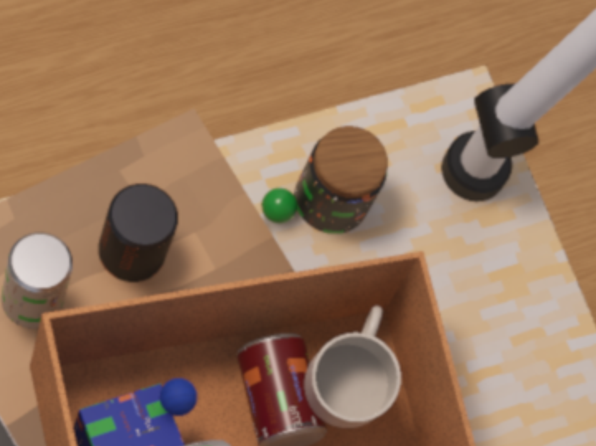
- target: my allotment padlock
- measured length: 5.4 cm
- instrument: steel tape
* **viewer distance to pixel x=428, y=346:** 239 cm
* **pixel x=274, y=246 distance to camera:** 254 cm
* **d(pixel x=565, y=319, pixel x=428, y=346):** 24 cm
